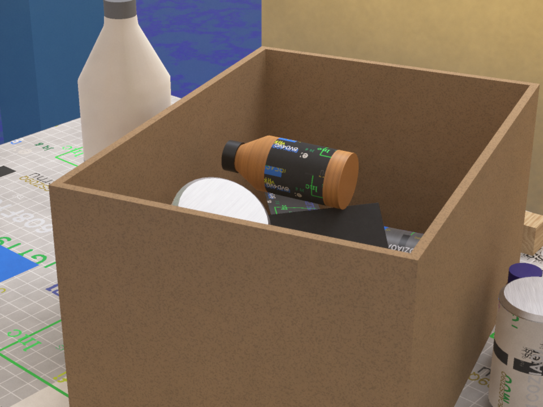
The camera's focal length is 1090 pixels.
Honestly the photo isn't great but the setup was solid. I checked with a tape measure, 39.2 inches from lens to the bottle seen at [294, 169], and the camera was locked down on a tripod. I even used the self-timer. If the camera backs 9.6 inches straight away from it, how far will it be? 48.8 inches
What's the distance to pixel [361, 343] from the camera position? 31.1 inches
